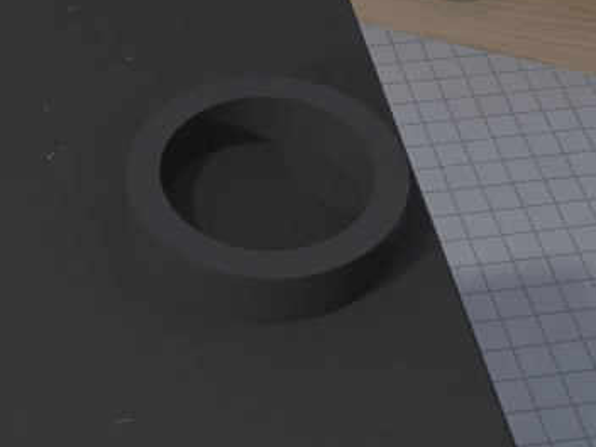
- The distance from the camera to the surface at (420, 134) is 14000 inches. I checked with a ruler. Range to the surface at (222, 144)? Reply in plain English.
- It's 18.9 inches away.
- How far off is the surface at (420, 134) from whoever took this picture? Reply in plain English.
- I think there's been a mix-up: it looks like 59.2 inches, not 14000 inches.
